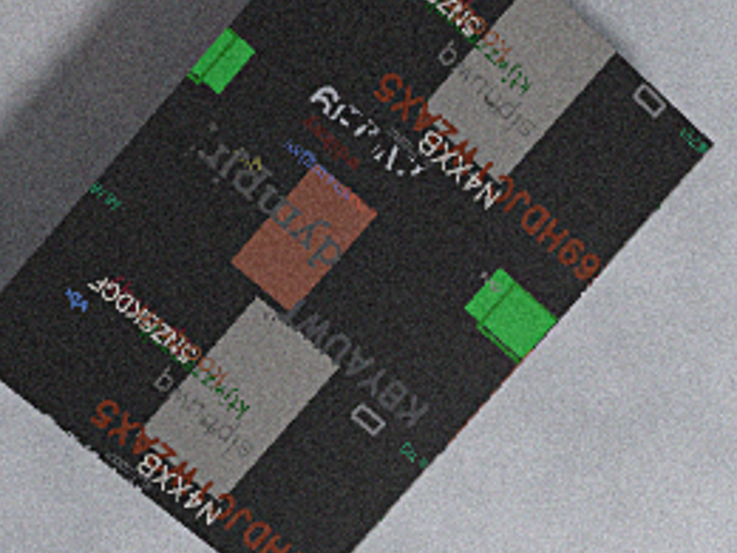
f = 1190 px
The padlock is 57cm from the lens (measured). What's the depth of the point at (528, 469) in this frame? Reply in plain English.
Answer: 44.5cm, roughly.
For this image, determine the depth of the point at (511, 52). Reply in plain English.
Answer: I'd estimate 39cm.
